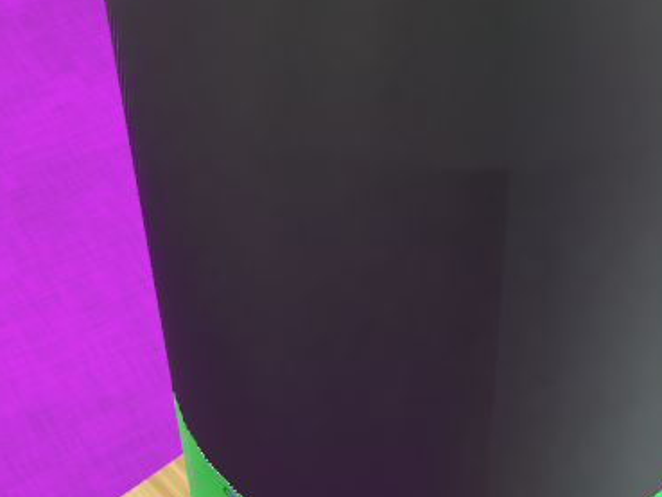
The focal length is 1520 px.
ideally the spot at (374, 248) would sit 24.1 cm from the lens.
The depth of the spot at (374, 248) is 16.8 cm.
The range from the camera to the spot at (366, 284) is 17.2 cm.
